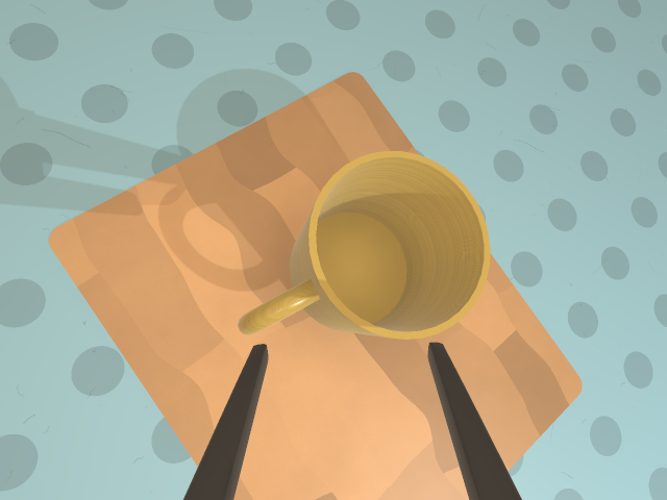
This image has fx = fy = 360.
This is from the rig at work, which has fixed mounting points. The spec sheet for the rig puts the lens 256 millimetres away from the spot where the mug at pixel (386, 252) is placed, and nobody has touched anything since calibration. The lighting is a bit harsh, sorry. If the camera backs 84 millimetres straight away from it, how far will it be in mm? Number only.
340
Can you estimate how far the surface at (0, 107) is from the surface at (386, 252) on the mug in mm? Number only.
262
